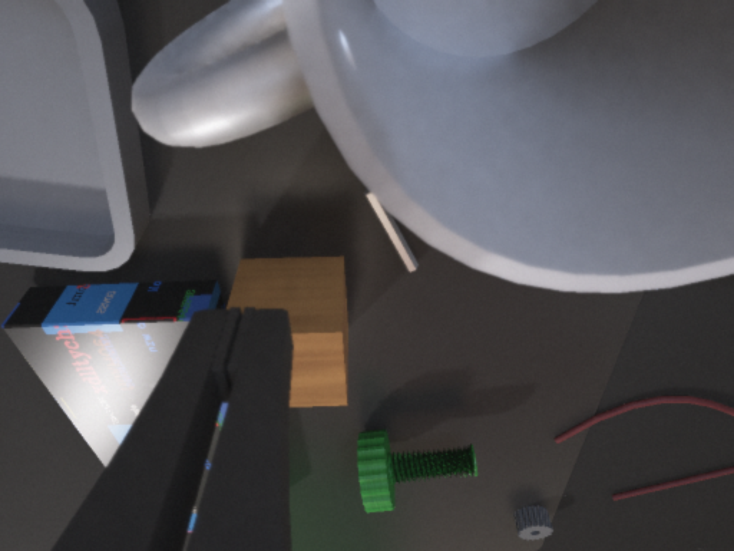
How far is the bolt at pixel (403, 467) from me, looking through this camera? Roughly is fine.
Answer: 24 cm
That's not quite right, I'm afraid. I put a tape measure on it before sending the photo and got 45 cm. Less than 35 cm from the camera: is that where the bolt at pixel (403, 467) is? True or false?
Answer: false
